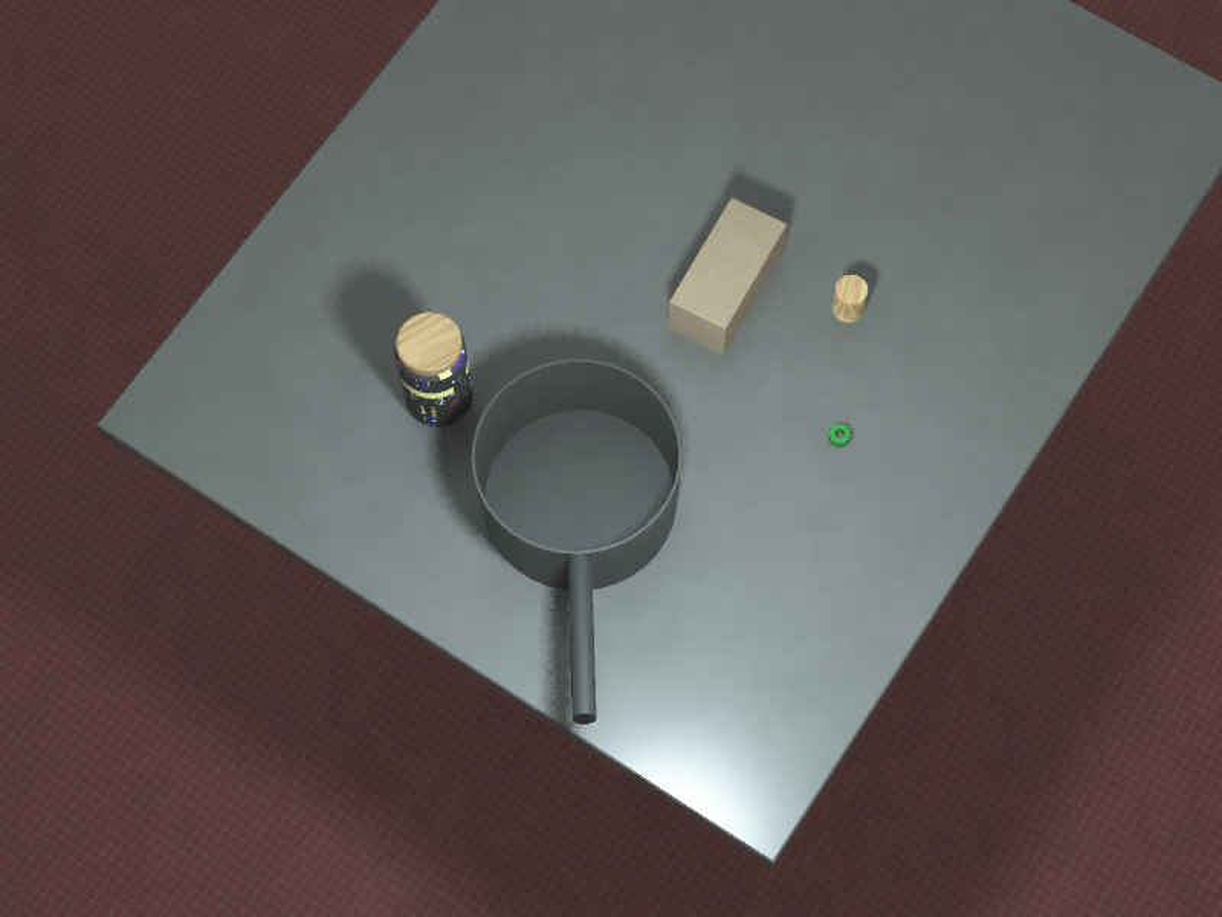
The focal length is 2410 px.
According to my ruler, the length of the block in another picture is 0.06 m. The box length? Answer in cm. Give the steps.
Distance ≈ 243.6 cm
Edge pixels: (690, 338), (763, 213)
Apparent size = √((763 - 690)² + (338 - 213)²) = 145 px
True size = distance × apparent size / focal length = 243.6 × 145 / 2410 = 14.7 cm
